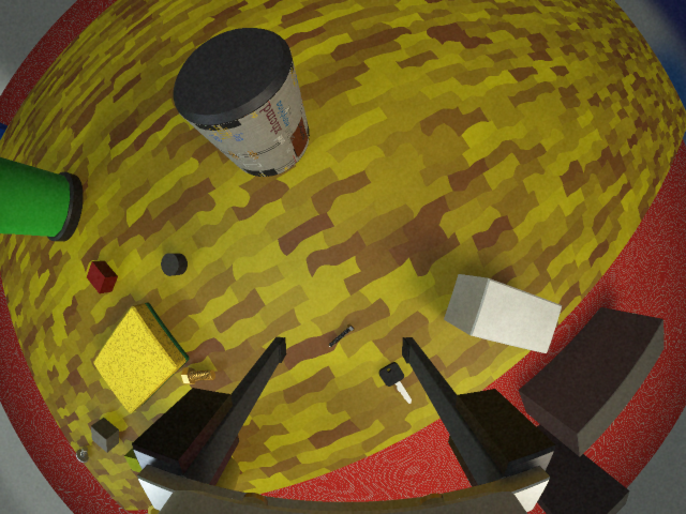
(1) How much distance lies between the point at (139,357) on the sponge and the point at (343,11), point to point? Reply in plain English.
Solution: I'd say 428 millimeters.
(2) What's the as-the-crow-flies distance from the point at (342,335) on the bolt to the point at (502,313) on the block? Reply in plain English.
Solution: Around 129 millimeters.
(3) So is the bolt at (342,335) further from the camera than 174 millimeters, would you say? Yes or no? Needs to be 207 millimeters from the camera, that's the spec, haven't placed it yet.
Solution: Yes
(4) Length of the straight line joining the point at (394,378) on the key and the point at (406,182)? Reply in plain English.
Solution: Just about 173 millimeters.
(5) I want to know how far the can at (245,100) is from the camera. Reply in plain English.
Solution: It's roughly 117 millimeters from the lens.
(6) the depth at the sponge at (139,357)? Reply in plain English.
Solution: It's roughly 198 millimeters from the lens.
